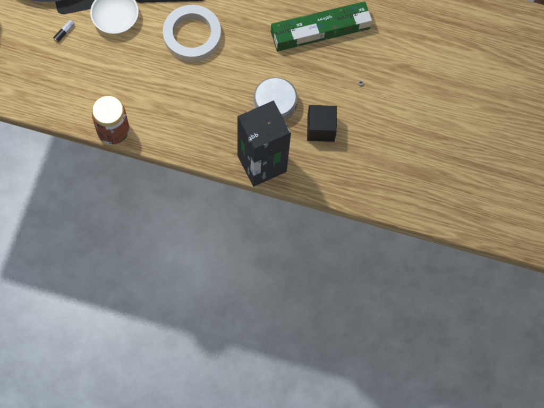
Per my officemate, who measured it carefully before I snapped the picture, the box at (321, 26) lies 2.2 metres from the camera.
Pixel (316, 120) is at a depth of 2.1 metres.
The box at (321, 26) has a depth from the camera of 2.2 metres.
